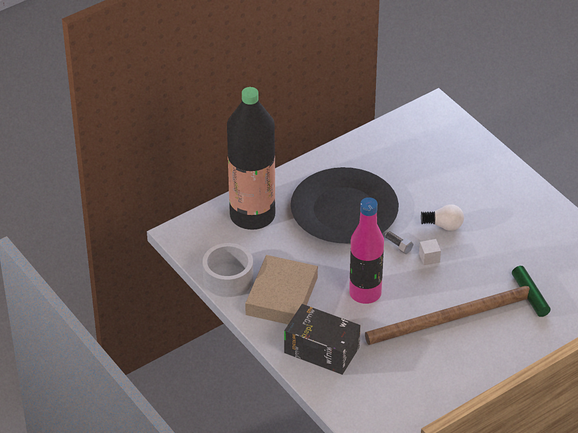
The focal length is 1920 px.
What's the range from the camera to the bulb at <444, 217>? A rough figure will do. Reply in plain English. 365 cm.
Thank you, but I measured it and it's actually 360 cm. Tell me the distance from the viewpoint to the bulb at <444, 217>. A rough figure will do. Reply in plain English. 360 cm.
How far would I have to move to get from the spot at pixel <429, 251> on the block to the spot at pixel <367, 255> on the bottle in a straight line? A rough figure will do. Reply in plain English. I get 18 cm.
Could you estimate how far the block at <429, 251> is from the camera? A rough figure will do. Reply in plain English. That's 355 cm.
